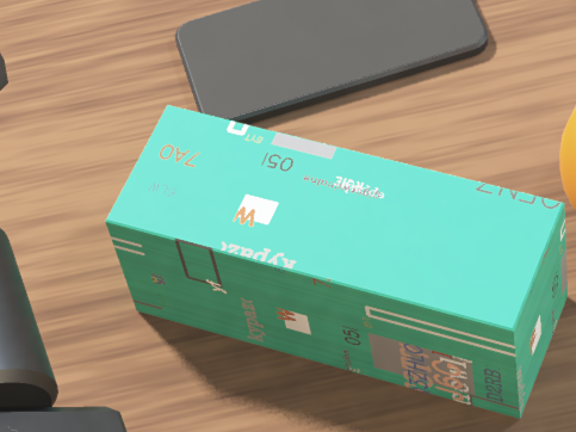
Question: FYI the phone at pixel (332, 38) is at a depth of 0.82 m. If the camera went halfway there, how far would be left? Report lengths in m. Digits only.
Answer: 0.41

